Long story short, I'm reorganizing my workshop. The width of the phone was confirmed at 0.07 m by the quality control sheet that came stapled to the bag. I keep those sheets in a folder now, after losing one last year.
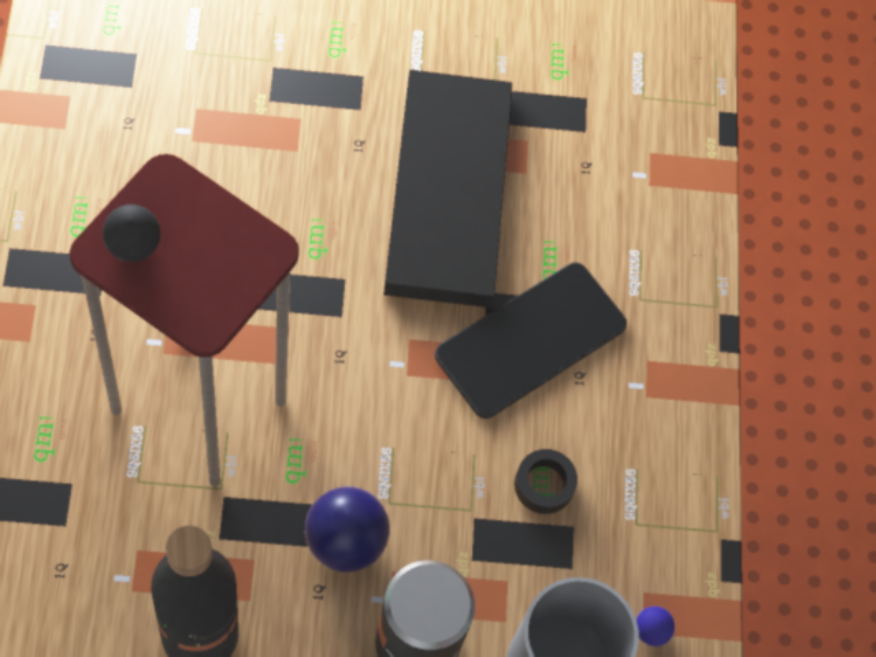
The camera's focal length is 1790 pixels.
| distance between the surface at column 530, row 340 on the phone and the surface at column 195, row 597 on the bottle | 0.38 m |
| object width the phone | 0.07 m |
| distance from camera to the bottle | 1.13 m |
